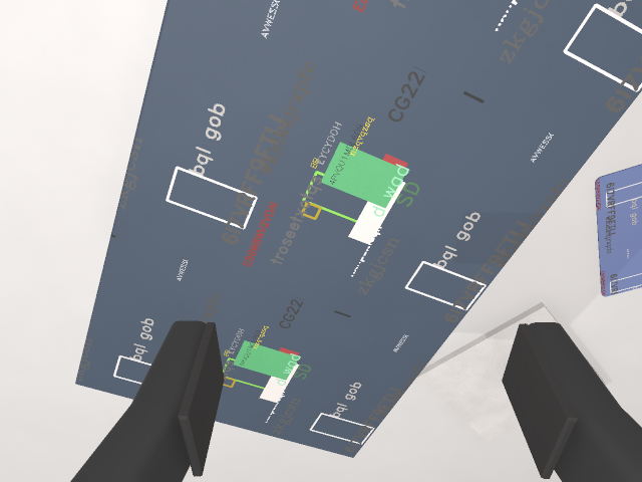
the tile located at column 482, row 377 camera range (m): 0.321
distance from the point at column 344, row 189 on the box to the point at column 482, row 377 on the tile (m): 0.231
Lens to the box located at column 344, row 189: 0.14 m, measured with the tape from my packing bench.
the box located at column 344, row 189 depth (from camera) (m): 0.14
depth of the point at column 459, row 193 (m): 0.141
